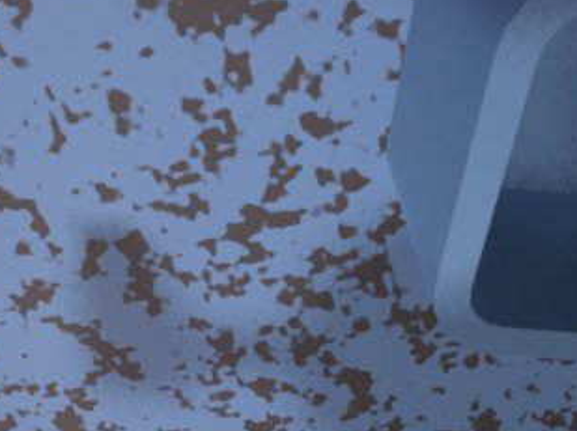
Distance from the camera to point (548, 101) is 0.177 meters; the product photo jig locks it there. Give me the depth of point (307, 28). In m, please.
0.171 meters
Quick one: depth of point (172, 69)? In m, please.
0.175 meters
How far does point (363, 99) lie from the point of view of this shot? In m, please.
0.18 meters
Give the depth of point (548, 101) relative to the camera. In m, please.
0.177 meters
